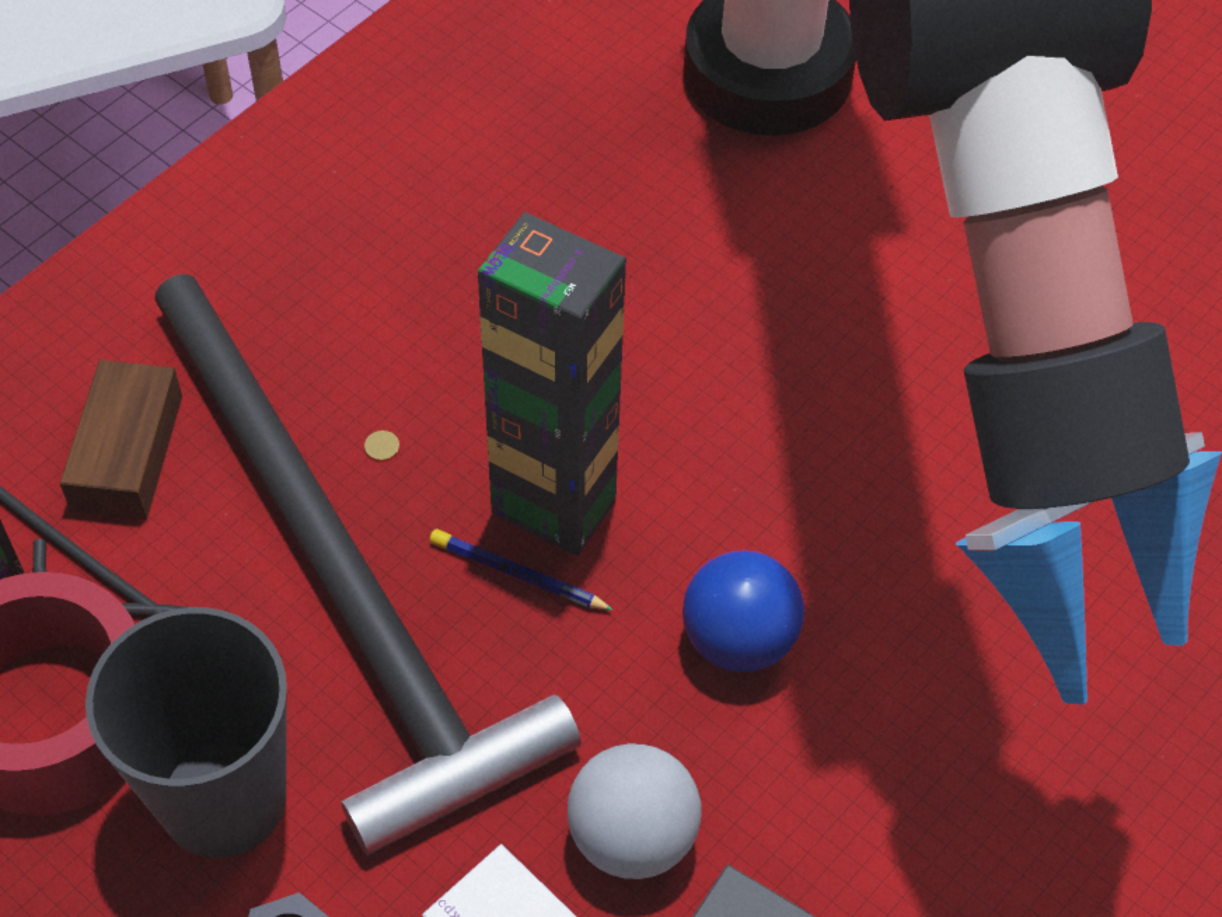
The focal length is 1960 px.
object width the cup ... 83 millimeters
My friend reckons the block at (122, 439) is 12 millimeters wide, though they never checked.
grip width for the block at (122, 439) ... 45 millimeters
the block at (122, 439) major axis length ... 81 millimeters
